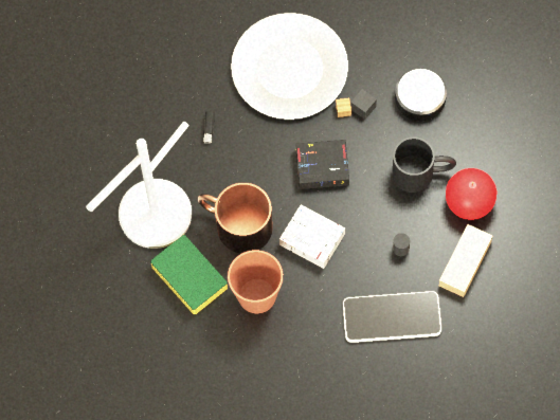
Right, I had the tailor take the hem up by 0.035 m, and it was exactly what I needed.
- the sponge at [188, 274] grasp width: 0.07 m
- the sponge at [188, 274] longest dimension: 0.11 m
